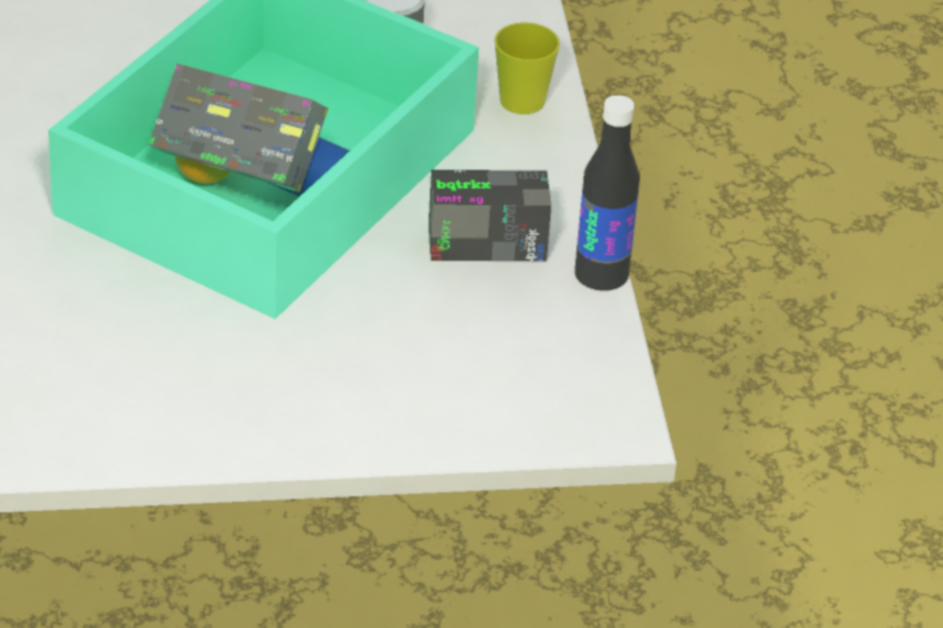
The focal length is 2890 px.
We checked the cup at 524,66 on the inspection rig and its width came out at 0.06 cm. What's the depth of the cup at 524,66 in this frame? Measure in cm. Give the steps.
0.06 cm can't be right, so I'll go by the picture.
Real size ≈ 6.4 cm
Edge pixels: (496, 68), (552, 68)
Size in pixels = 552 − 496 = 56 px
Distance from the camera = focal length × real size / size in pixels = 2890 × 6.4 / 56 = 330.3 cm
